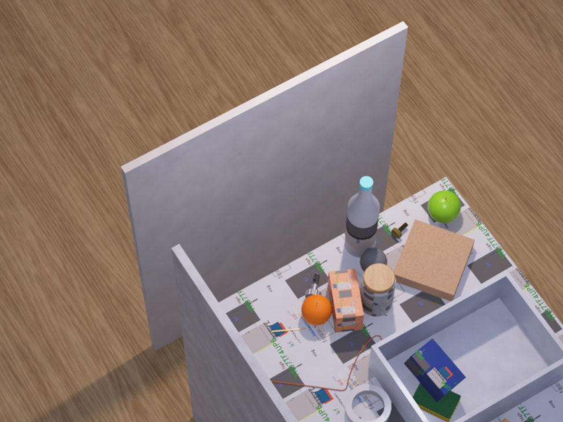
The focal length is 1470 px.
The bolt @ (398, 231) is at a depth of 3.6 metres.
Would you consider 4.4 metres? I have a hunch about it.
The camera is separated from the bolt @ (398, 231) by 3.6 metres.
